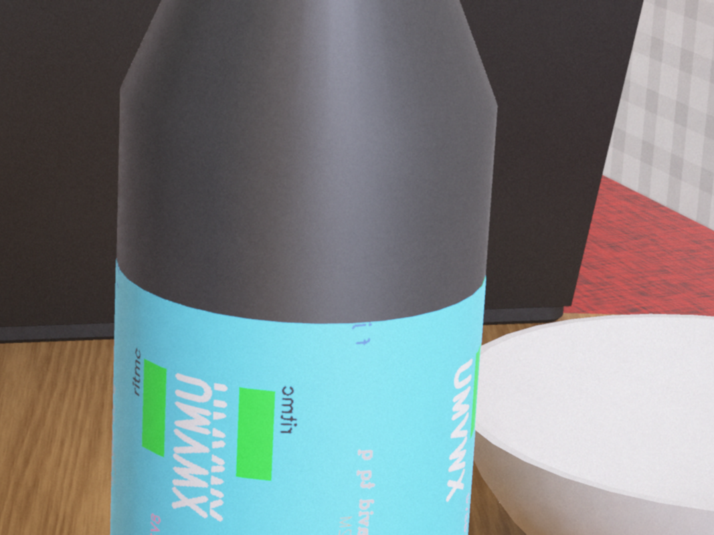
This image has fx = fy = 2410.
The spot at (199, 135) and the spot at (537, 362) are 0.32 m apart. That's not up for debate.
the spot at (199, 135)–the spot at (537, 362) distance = 0.32 m
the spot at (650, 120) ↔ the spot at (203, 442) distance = 0.887 m
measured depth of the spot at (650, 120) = 1.328 m
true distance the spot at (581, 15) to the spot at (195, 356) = 0.406 m
